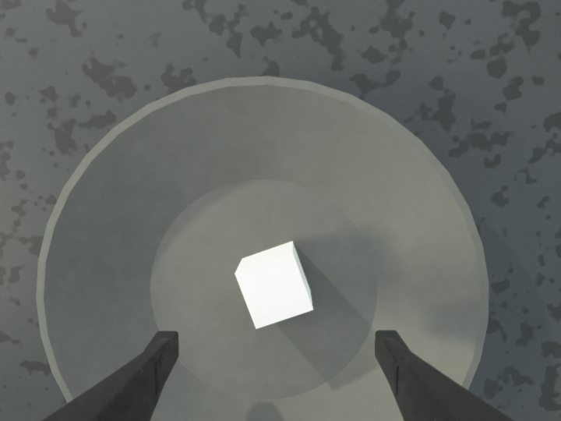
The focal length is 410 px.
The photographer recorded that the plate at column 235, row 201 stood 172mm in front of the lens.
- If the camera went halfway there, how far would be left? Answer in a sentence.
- That would be 86mm.
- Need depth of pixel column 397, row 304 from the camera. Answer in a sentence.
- That's 172mm.
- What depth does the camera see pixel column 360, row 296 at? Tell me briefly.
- 176mm from the camera.
